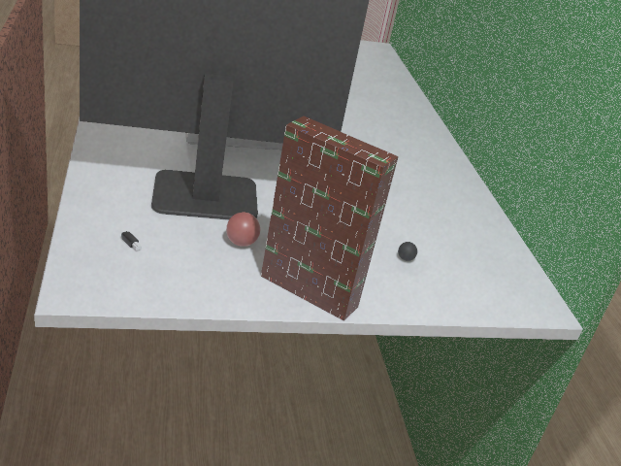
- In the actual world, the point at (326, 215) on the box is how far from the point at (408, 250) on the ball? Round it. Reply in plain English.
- The vector from the point at (326, 215) on the box to the point at (408, 250) on the ball has a length of 0.3 meters.
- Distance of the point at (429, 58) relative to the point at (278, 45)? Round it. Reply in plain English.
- Taking depth into account, the point at (278, 45) and the point at (429, 58) are 1 meter apart.
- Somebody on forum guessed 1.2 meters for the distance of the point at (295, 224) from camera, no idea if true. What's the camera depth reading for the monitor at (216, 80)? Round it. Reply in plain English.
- The camera is separated from the monitor at (216, 80) by 1.4 meters.
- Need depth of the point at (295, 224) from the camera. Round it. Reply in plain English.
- The point at (295, 224) sits 1.3 meters from the camera.
